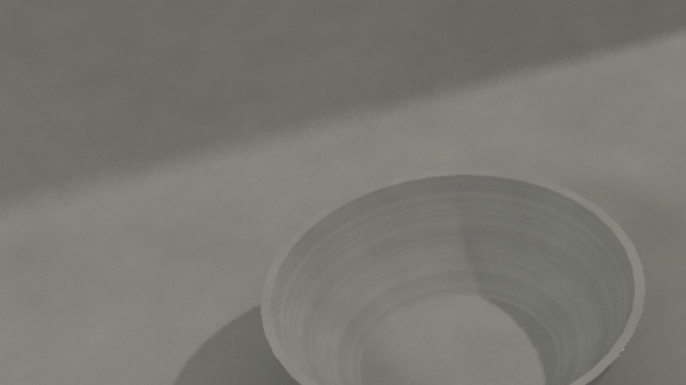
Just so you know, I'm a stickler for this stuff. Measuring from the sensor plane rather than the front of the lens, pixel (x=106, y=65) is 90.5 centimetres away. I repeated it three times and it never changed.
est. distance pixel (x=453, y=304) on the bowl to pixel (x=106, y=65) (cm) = 22.5
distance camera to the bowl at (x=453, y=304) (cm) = 75.7
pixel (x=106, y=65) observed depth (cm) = 90.5
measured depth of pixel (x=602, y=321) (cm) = 72.2
